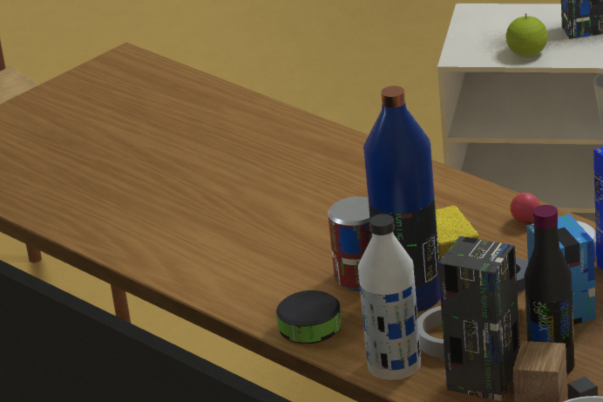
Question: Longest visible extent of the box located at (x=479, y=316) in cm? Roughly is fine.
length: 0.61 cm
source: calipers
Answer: About 20 cm, going by the photo. Is 0.61 cm a typo?

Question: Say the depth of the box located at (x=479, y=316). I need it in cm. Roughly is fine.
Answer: 279 cm

